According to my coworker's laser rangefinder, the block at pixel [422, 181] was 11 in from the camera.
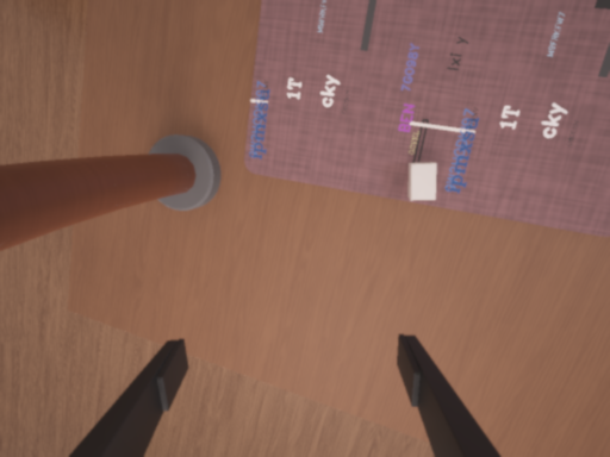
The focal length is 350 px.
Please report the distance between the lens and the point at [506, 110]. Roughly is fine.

11 in

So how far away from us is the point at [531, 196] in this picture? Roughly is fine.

11 in

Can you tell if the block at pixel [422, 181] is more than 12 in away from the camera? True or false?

False

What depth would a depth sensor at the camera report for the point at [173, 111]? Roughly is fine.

13 in

